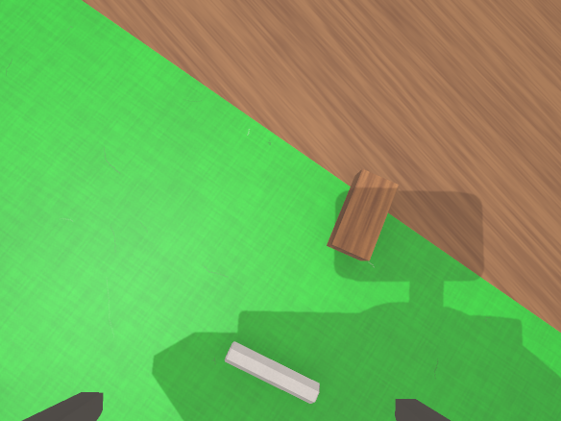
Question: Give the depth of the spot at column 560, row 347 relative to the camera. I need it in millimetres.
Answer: 177 mm

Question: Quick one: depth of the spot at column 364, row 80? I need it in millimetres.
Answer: 191 mm

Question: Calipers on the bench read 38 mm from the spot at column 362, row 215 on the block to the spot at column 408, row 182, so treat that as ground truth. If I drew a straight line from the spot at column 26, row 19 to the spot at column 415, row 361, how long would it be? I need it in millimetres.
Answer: 263 mm

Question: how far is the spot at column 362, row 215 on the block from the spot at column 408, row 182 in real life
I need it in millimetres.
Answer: 38 mm

